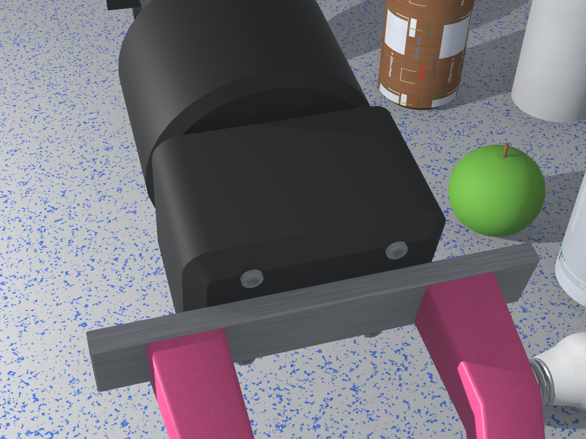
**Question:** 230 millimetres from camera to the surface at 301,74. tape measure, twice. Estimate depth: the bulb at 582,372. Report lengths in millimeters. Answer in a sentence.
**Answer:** The bulb at 582,372 has a depth from the camera of 488 millimetres.

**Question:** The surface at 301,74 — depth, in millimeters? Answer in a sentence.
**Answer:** The depth at the surface at 301,74 is 230 millimetres.

